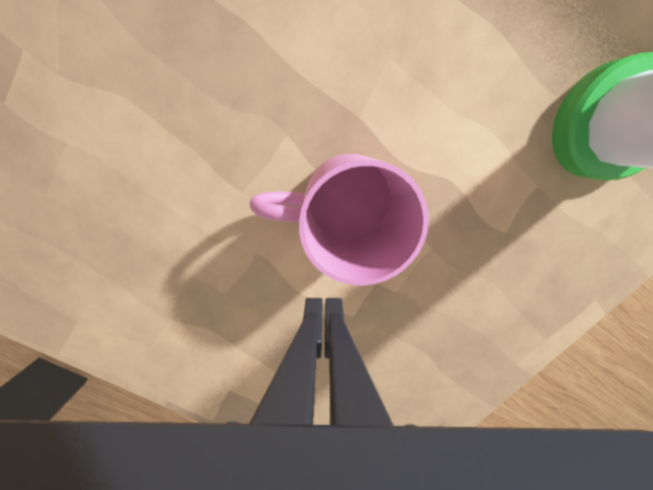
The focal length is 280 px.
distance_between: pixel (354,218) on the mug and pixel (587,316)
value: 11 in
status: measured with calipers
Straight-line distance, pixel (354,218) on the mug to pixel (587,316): 11 in.
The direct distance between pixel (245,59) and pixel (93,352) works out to 13 in.
